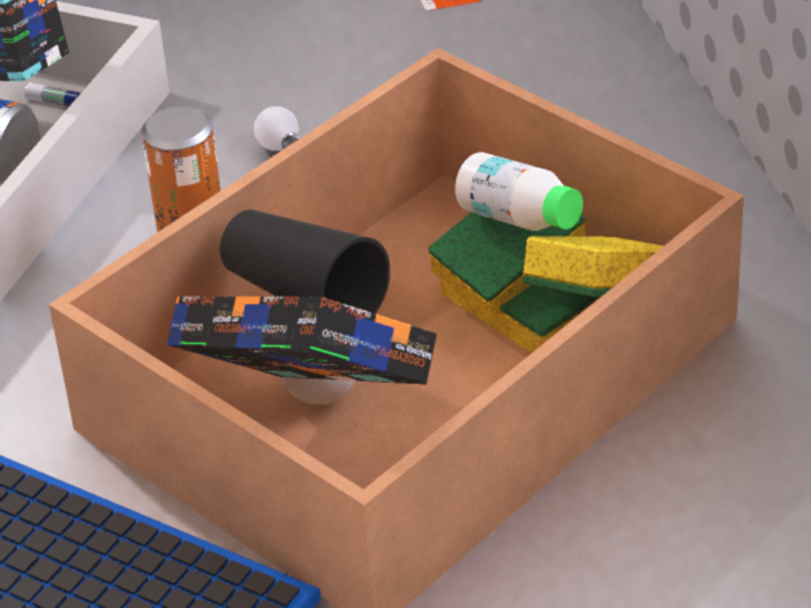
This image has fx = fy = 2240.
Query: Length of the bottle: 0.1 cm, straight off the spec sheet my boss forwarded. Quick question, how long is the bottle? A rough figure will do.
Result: 0.1 cm can't be right. It looks like about 0.1 metres.
